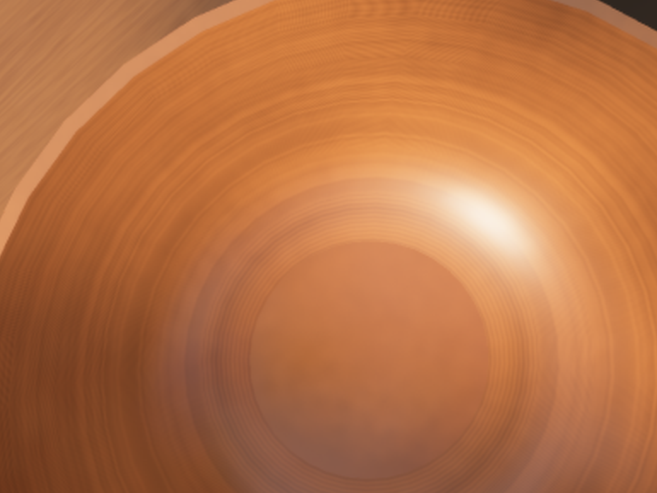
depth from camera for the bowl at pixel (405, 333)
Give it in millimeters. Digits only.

198

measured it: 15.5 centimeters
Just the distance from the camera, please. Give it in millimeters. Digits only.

155

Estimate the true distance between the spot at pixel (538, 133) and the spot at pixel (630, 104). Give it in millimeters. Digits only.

20

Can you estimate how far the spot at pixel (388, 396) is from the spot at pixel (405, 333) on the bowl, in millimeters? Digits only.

16

